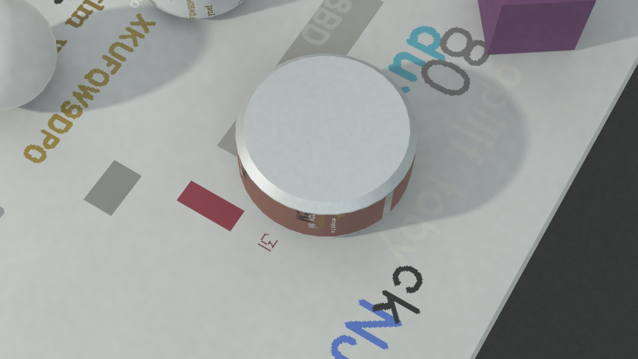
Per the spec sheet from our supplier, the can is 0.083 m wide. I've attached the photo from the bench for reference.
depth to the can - 0.463 m
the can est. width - 0.083 m
